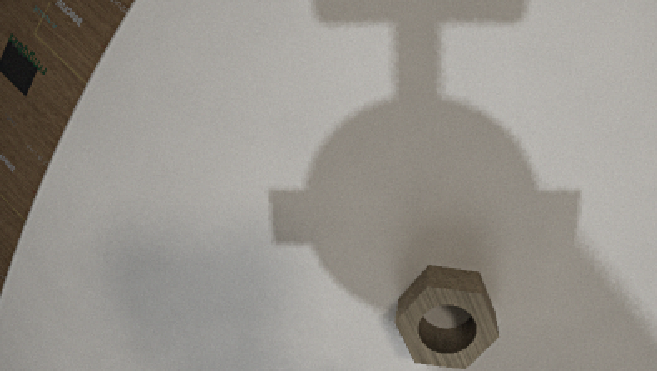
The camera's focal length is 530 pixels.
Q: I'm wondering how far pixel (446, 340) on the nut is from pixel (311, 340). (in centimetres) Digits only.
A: 5.4
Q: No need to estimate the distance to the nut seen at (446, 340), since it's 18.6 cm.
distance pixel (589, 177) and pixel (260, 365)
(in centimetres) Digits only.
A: 15.1
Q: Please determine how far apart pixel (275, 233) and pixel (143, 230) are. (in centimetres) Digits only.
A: 5.7
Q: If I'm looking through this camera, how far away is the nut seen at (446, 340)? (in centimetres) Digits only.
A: 18.6
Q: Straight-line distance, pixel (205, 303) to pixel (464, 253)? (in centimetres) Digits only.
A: 10.6
